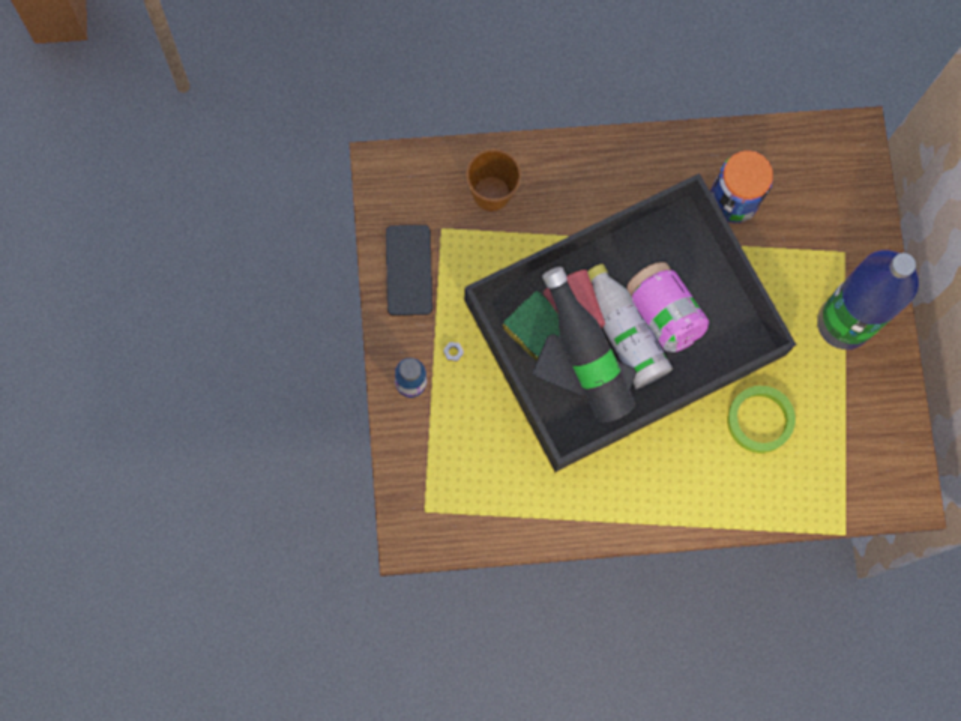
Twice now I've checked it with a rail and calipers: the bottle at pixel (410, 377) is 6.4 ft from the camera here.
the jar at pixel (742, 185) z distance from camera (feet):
6.6
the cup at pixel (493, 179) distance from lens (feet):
6.9
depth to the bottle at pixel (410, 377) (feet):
6.4
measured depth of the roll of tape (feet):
6.7
